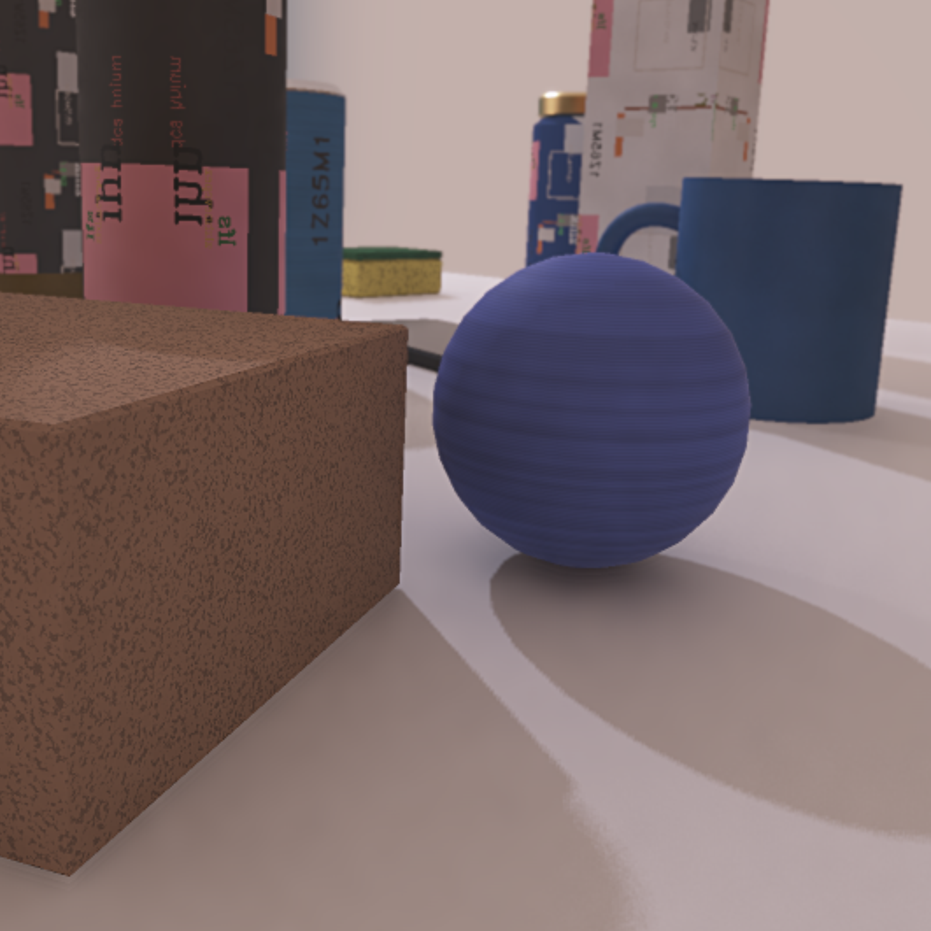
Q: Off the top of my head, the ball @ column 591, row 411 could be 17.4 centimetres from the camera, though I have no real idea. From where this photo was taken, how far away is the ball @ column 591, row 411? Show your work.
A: Actual size ≈ 6.2 cm
Edge pixels: (433, 410), (749, 410)
Size in pixels = 749 - 433 = 316 px
Focal length ≈ 1100 px
Distance from the camera = focal length * actual size / size in pixels = 1100 * 6.2 / 316 = 21.6 cm
